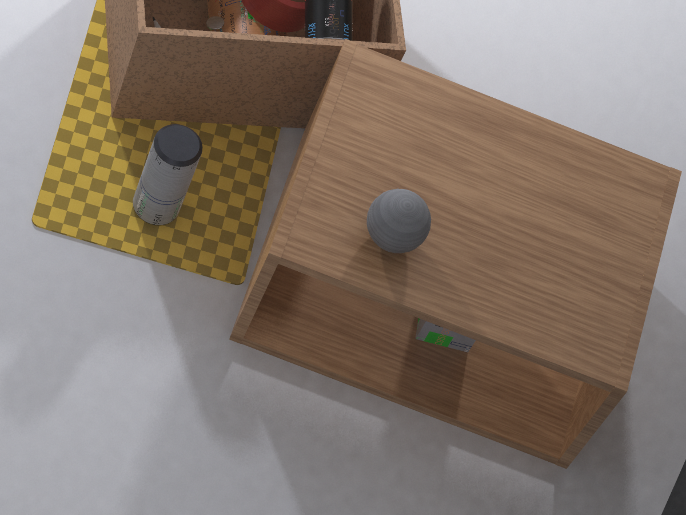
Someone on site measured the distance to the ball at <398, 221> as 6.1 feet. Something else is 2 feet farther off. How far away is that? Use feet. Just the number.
8.1
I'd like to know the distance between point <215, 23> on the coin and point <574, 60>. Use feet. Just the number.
1.2
